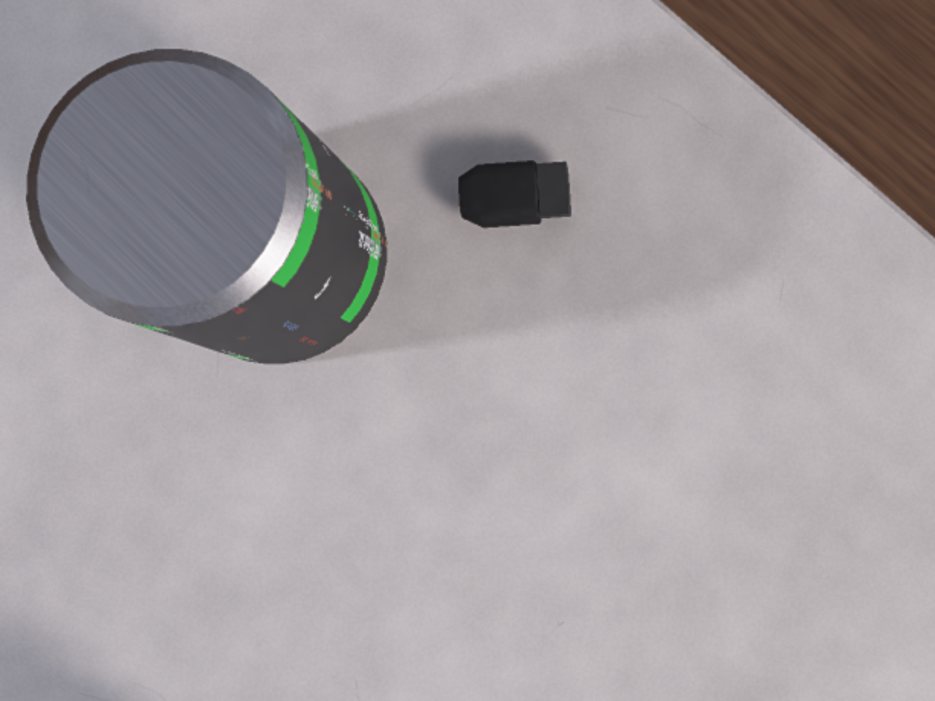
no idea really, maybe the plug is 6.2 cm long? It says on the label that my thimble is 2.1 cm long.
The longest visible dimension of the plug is 3.2 cm.
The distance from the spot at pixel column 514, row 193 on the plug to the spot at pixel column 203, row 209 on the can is 12.7 cm.
